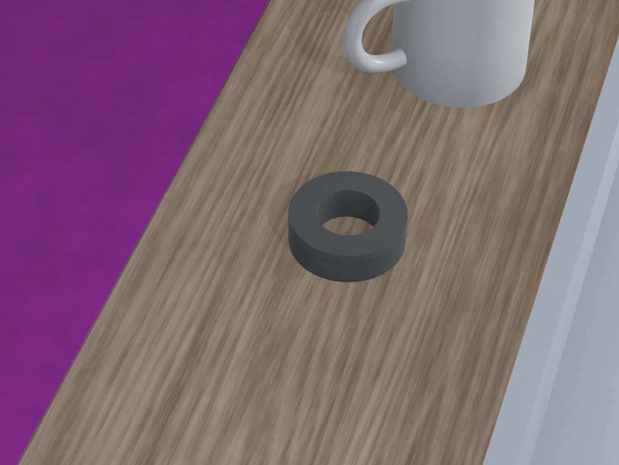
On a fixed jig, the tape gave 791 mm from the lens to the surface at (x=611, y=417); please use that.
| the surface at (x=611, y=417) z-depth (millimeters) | 791 |
